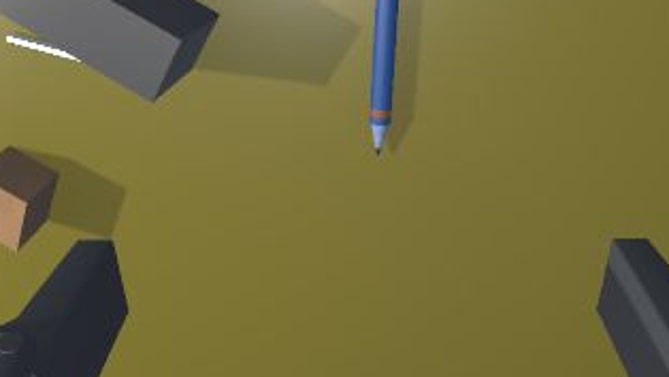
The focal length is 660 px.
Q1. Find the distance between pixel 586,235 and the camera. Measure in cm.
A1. 31.2 centimeters or so.

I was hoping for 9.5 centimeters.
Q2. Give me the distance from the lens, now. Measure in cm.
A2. 31.2 centimeters or so.

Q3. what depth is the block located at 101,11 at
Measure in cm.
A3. Somewhere near 24.9 centimeters.

